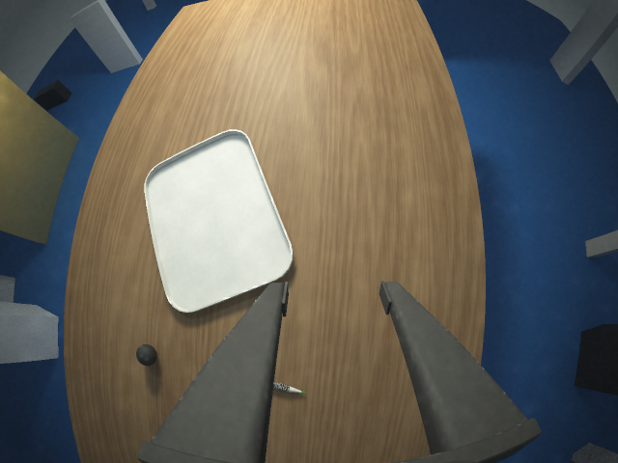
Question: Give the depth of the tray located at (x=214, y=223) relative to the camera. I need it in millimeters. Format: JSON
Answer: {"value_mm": 432}

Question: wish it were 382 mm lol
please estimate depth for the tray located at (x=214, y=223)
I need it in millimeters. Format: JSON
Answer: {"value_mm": 432}

